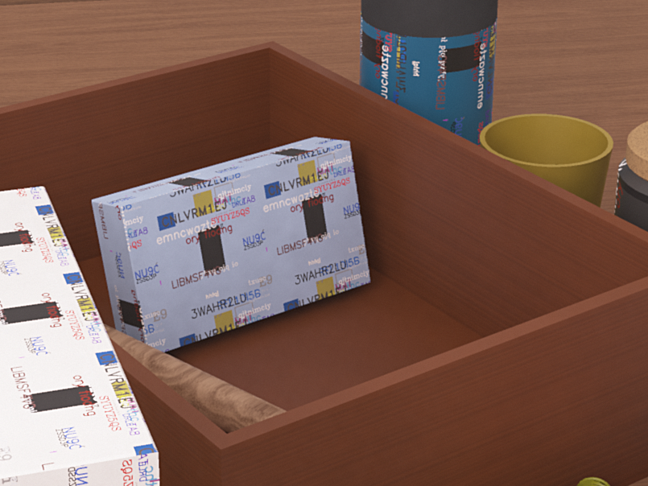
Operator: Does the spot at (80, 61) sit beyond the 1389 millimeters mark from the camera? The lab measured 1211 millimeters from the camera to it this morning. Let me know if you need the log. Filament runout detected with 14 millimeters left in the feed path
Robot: no
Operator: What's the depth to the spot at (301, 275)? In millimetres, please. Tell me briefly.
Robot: Depth: 882 millimeters.
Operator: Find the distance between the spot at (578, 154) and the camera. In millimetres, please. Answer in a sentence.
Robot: The depth is 892 millimeters.
